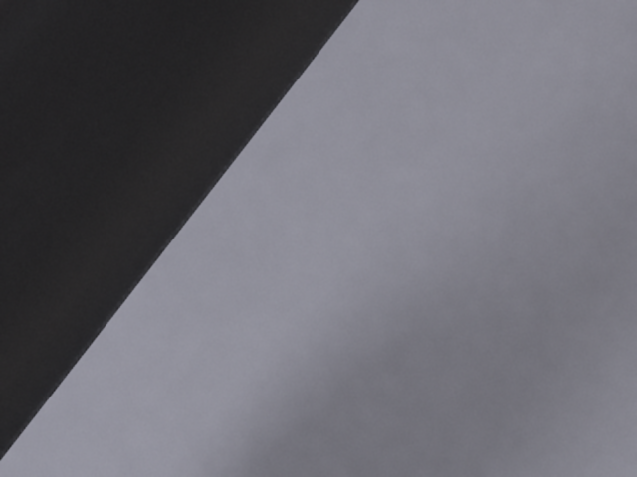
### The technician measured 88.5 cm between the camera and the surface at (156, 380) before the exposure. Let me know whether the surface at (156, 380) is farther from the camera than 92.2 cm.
No

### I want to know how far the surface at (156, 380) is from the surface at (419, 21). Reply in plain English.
Straight-line distance, the surface at (156, 380) to the surface at (419, 21): 21 cm.

